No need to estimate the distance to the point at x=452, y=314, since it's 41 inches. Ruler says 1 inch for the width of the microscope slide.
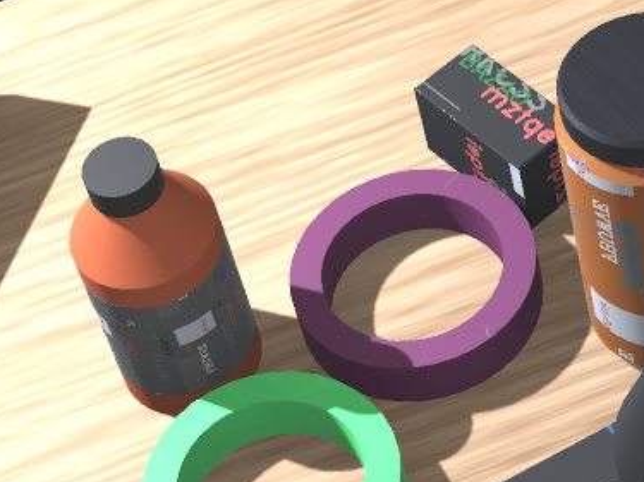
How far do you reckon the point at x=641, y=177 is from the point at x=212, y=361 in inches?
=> 7.4
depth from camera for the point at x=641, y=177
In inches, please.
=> 36.1
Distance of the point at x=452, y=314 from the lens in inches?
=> 41
